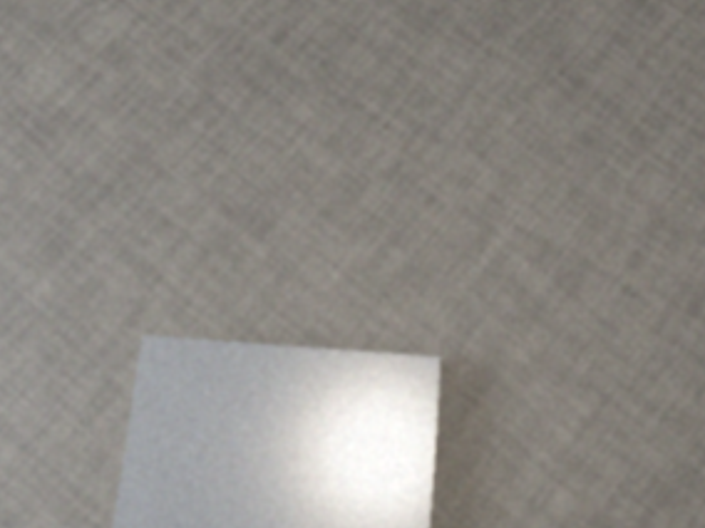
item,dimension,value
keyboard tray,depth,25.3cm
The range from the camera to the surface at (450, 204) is 19.2cm.
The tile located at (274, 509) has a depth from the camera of 16.9cm.
